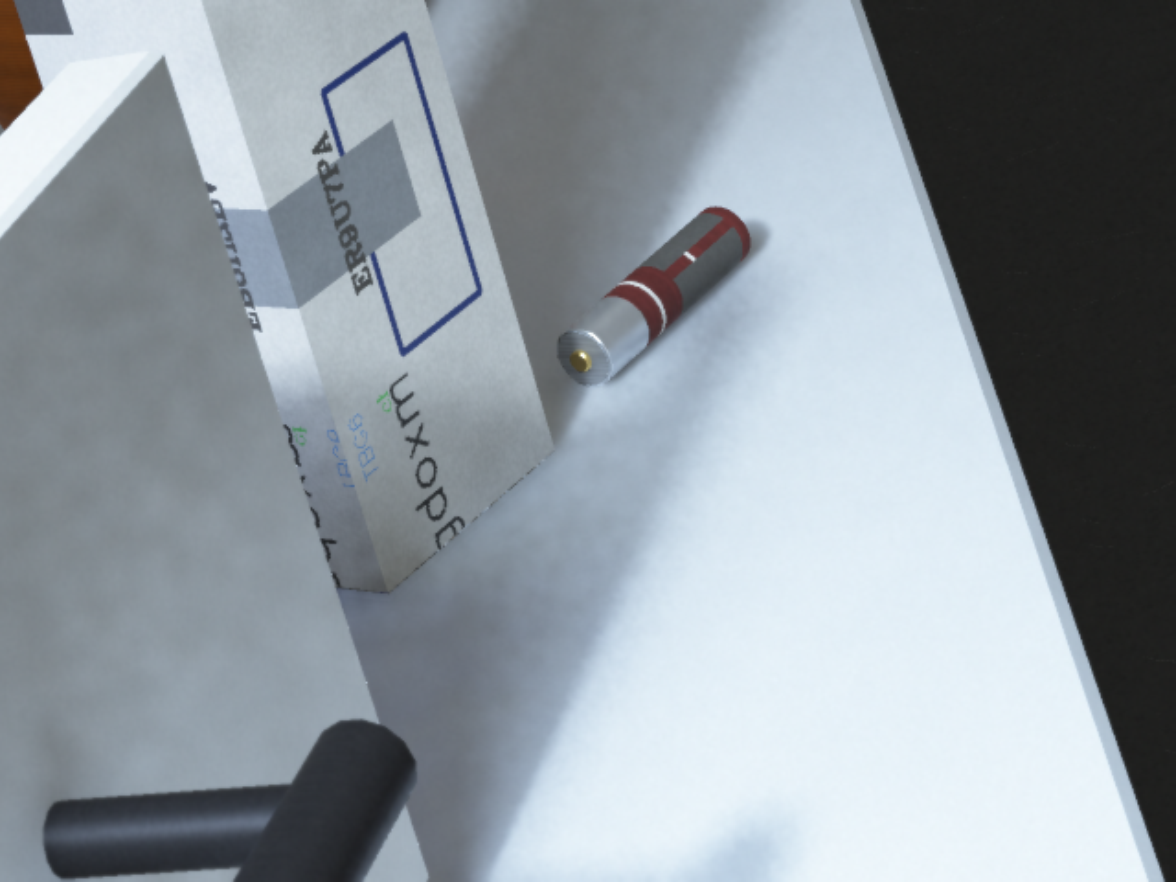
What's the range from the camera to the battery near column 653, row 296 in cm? 63.1 centimetres
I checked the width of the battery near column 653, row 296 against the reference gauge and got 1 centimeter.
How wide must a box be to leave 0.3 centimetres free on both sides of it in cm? 1.6 centimetres
